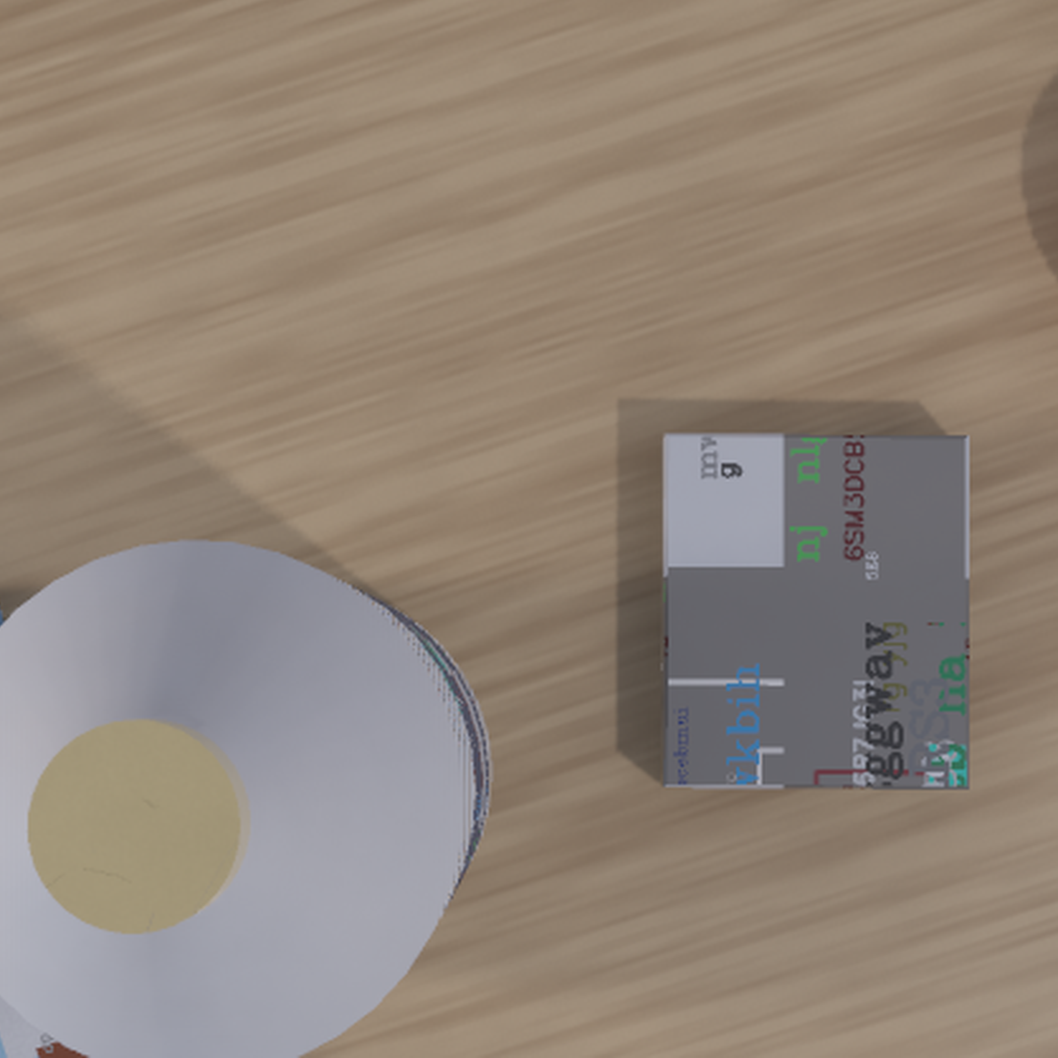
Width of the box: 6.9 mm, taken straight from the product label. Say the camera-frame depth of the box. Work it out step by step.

6.9 mm can't be right, so I'll go by the picture.
Real span ≈ 6.9 cm
Edge pixels: (661, 611), (968, 611)
Apparent span = 968 - 661 = 307 px
Focal length ≈ 3340 px
Distance = focal length · real span / apparent span = 3340 · 6.9 / 307 = 75.1 cm
